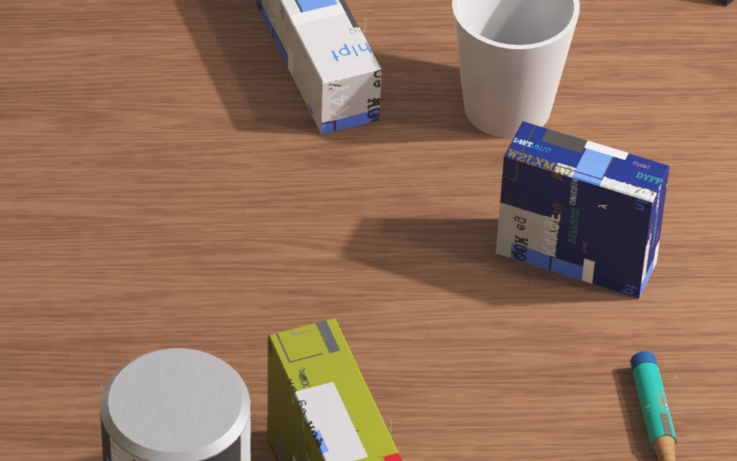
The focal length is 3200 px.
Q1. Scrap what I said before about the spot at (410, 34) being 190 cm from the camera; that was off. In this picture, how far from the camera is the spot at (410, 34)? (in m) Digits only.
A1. 1.91

